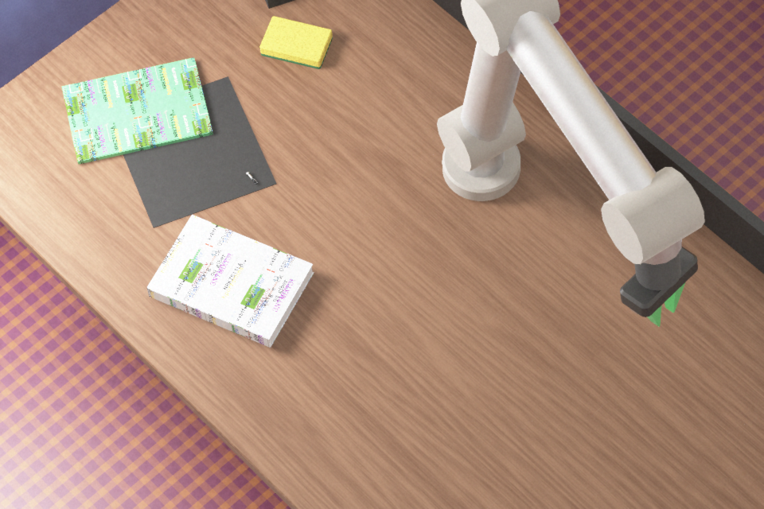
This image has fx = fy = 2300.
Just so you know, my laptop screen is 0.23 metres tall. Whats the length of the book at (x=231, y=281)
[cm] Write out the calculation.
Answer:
Distance from the camera ~ 391.7 cm
Opposite edges: (168, 253), (293, 306)
Size in pixels = sqrt((293 - 168)**2 + (306 - 253)**2) = 136 px
Physical size = distance from the camera * size in pixels / focal length = 391.7 * 136 / 2300 = 23.2 cm
